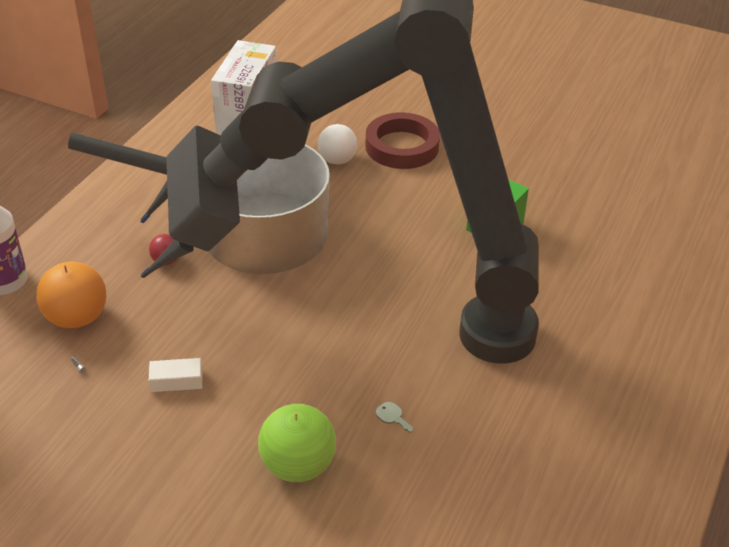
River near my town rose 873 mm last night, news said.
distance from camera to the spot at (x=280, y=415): 1087 mm.
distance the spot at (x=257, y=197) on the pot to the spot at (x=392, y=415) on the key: 423 mm.
